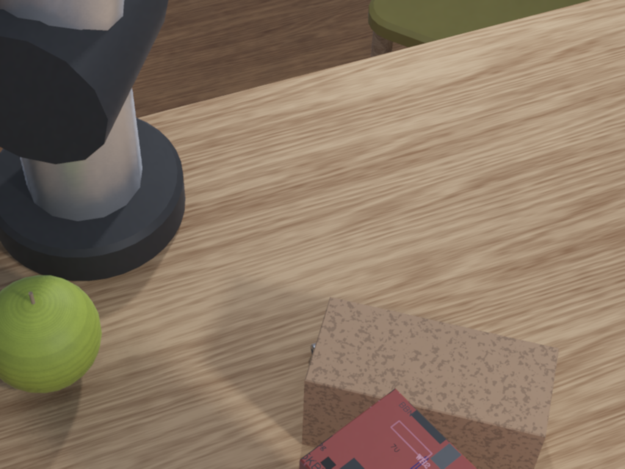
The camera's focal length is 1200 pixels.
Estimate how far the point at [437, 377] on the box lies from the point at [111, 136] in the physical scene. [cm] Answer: They're about 26 centimetres apart.
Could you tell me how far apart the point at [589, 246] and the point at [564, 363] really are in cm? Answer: ~10.4 centimetres
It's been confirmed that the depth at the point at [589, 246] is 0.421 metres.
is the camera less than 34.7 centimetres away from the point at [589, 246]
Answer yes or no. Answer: no
